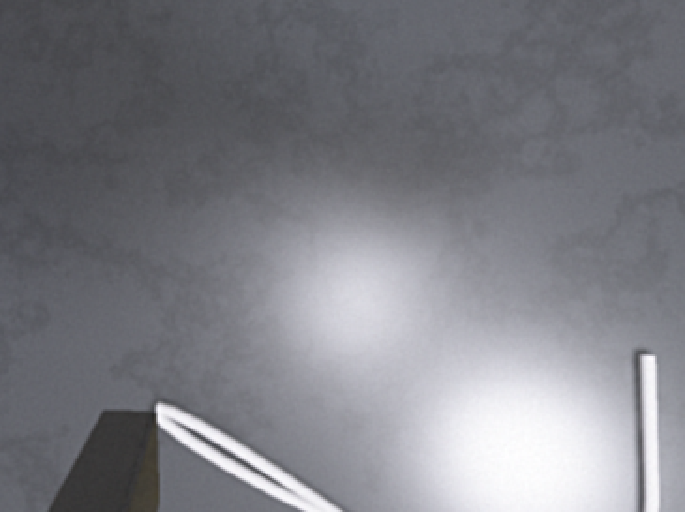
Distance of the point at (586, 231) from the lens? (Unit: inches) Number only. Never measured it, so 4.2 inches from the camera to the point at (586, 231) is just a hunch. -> 8.1
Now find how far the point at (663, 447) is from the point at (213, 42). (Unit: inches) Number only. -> 7.7
